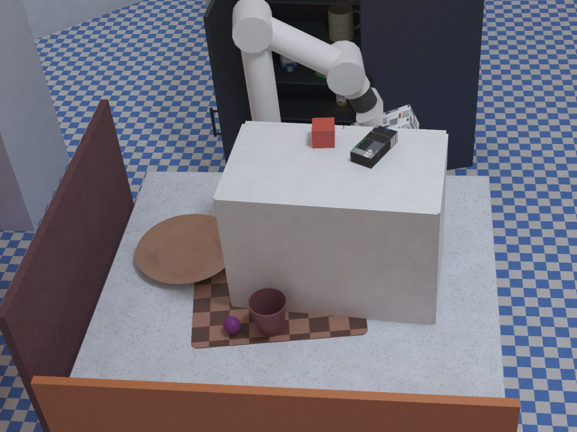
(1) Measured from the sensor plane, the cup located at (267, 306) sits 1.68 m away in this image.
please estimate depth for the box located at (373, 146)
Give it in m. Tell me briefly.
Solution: Depth: 1.59 m.
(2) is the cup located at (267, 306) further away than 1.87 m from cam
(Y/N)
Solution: N.
